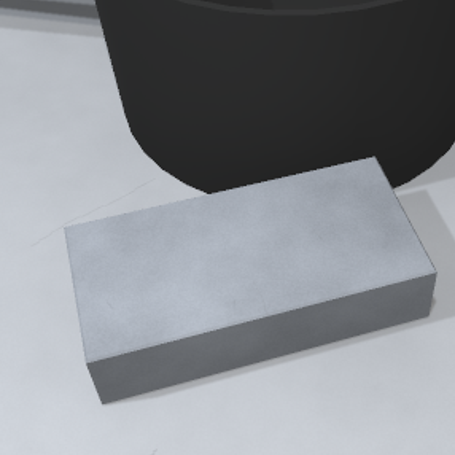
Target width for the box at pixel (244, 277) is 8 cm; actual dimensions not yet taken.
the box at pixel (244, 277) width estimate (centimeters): 7
